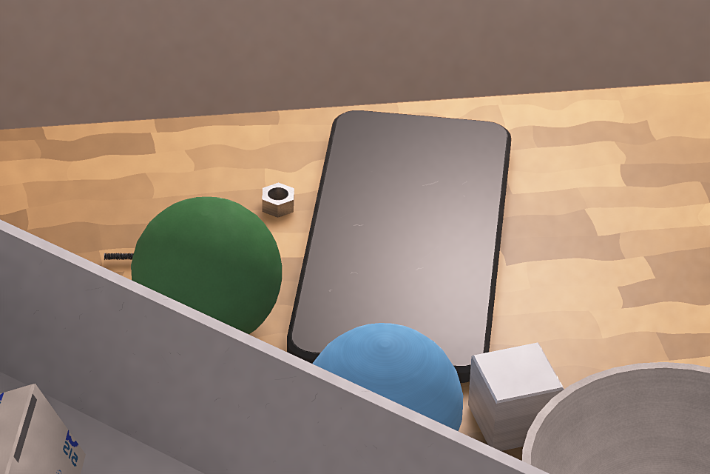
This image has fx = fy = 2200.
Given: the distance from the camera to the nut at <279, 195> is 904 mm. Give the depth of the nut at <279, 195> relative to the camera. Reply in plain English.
The nut at <279, 195> is at a depth of 904 mm.
